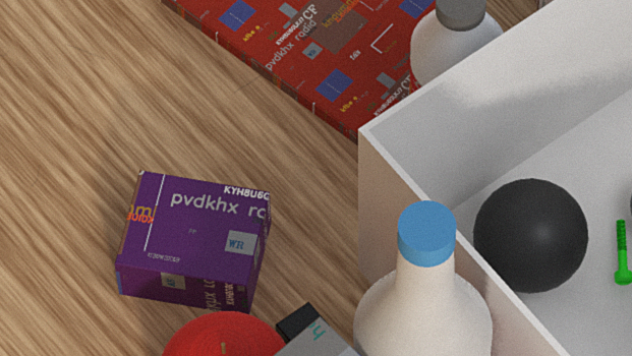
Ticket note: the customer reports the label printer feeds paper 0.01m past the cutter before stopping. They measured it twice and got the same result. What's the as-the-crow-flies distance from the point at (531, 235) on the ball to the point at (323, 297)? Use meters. 0.14m.
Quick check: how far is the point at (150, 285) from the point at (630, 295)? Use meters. 0.3m.
